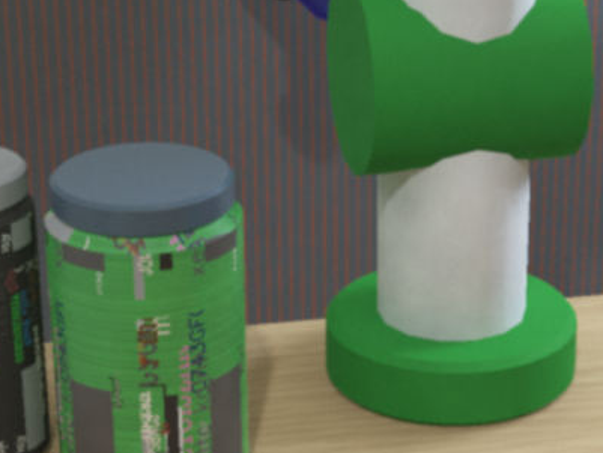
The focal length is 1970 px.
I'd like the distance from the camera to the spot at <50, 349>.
1032 mm
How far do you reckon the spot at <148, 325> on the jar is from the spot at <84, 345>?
32 mm
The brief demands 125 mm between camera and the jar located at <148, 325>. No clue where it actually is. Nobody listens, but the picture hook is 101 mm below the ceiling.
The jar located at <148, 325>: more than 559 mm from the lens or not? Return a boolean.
True
